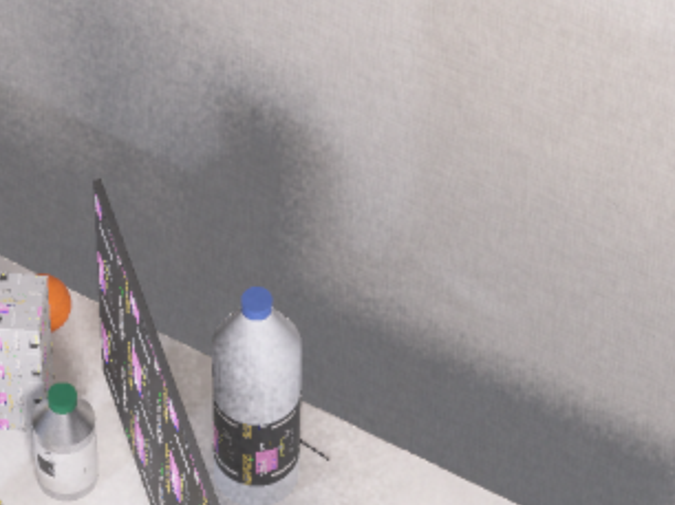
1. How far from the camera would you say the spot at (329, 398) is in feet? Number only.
16.8
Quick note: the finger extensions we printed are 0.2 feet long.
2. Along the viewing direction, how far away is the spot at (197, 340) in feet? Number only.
17
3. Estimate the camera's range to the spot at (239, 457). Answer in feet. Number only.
14.3
